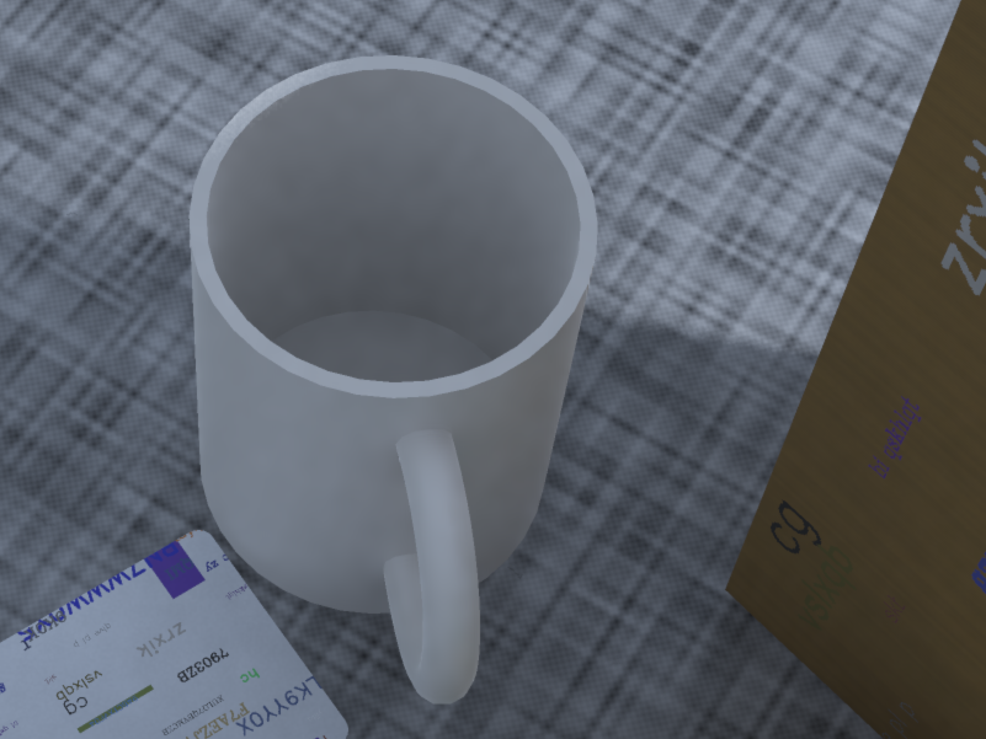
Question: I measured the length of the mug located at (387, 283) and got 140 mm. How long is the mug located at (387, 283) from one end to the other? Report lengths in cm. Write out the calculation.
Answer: True size: about 14.0 cm (given)
No estimate is needed, so the answer is 14.0 cm.
